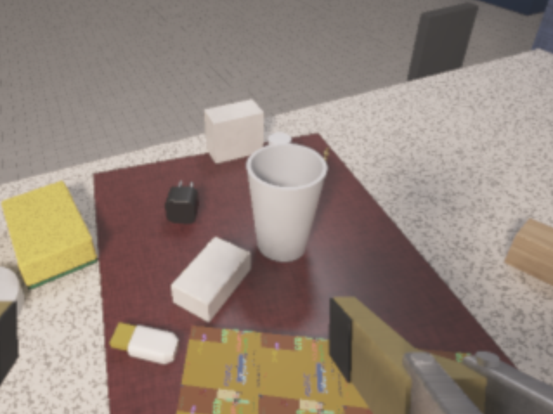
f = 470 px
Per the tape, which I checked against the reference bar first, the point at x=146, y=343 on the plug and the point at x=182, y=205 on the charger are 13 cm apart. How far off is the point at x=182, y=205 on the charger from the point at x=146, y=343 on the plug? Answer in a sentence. That's given as 13 cm.
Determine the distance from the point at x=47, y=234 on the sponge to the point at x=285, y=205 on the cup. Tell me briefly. 19.2 cm
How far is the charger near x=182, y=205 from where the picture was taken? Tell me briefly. 40.6 cm from the camera.
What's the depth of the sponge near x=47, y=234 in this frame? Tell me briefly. Depth: 36 cm.
